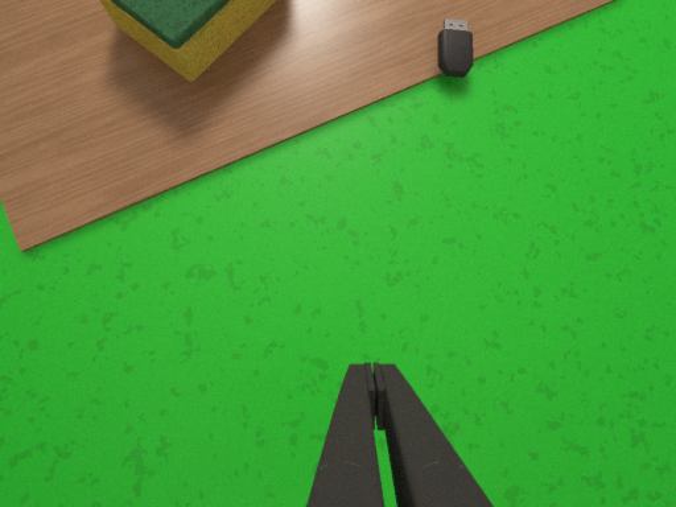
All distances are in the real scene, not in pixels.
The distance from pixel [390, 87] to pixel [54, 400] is 9.4 inches.
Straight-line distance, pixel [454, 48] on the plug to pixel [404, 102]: 1.7 inches.
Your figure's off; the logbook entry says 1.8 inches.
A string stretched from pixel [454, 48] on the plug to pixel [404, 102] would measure 1.8 inches.
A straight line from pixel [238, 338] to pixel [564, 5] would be 12.3 inches long.
